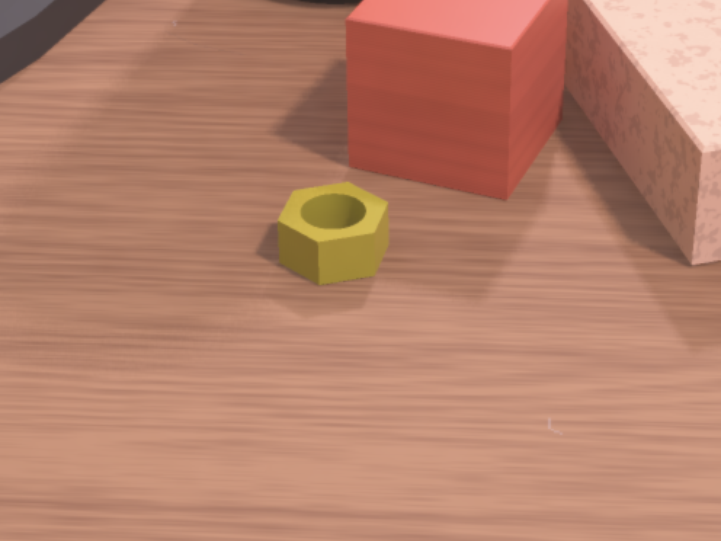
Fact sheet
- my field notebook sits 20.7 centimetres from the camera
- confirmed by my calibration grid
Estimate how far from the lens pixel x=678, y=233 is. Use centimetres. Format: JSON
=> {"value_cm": 39.4}
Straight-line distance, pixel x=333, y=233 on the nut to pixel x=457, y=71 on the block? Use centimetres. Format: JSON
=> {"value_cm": 4.3}
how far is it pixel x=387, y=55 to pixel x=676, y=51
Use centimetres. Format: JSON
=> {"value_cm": 5.9}
